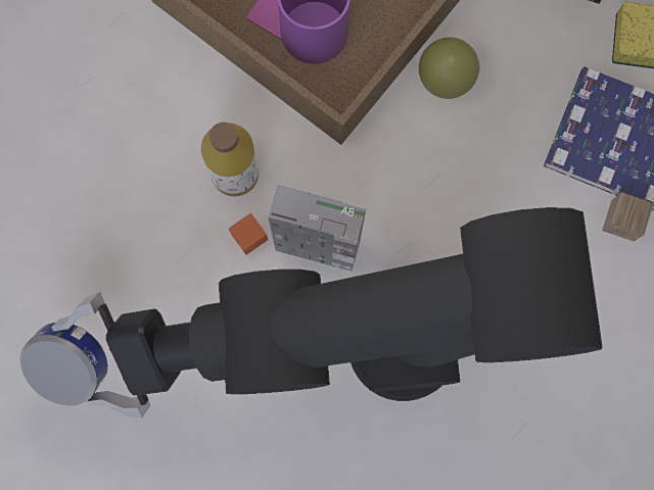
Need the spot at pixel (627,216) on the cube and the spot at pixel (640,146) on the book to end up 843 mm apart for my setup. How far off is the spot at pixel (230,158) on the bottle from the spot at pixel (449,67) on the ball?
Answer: 282 mm
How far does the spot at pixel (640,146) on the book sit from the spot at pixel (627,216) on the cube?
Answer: 100 mm
